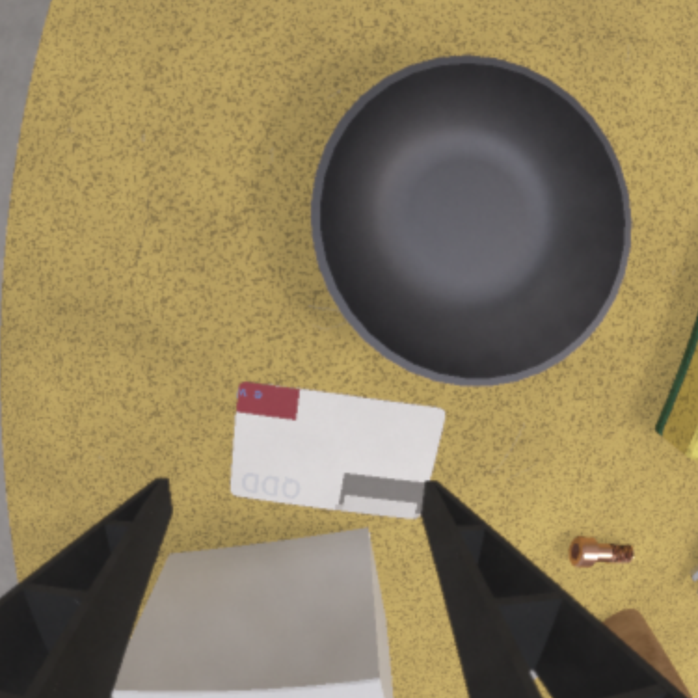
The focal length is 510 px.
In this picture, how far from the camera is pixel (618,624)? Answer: 23.4 cm.
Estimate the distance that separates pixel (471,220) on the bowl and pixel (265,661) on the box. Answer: I get 17.5 cm.
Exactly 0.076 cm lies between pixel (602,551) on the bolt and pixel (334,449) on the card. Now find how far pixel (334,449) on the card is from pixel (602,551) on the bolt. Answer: Roughly 14.4 cm. The 0.076 cm figure must have the wrong number or unit.
